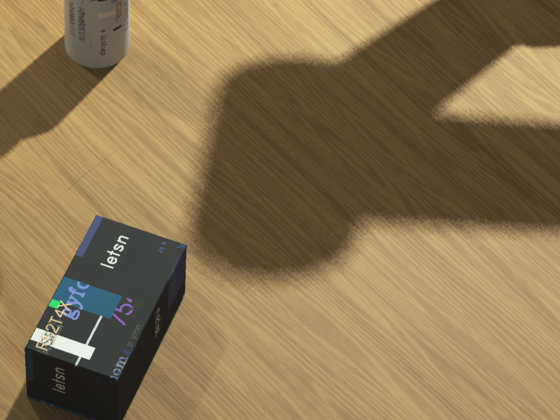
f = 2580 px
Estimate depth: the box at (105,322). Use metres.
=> Measured from the camera, the box at (105,322) is 1.86 m away.
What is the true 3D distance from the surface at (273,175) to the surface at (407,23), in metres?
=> The straight-line distance between the surface at (273,175) and the surface at (407,23) is 0.2 m.
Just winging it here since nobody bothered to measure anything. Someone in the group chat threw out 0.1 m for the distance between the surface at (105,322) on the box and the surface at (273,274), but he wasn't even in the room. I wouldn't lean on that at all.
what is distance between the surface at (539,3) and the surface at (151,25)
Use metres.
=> A straight line from the surface at (539,3) to the surface at (151,25) would be 0.32 m long.
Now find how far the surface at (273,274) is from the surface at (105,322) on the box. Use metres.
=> From the surface at (105,322) on the box to the surface at (273,274) it is 0.17 m.
